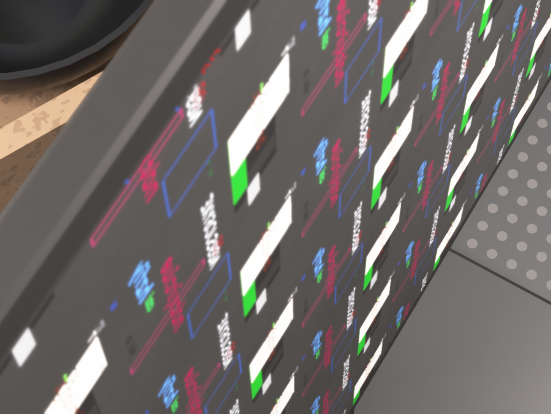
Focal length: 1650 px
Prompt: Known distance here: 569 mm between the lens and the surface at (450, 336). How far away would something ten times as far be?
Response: 5690 mm

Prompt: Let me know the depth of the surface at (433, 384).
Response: 562 mm

